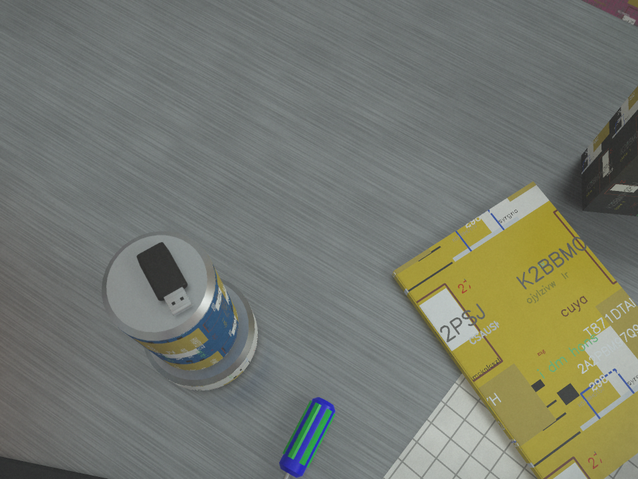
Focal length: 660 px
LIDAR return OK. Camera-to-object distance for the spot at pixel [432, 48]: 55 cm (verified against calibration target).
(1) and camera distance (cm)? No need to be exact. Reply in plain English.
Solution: The spot at pixel [432, 48] sits 55 cm from the camera.
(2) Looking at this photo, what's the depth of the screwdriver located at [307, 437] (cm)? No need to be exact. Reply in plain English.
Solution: The depth of the screwdriver located at [307, 437] is 43 cm.
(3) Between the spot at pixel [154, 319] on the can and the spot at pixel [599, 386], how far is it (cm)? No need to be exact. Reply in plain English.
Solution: The 3D distance between the spot at pixel [154, 319] on the can and the spot at pixel [599, 386] comes to 30 cm.
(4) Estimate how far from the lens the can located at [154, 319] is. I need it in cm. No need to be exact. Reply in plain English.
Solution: The camera is separated from the can located at [154, 319] by 33 cm.
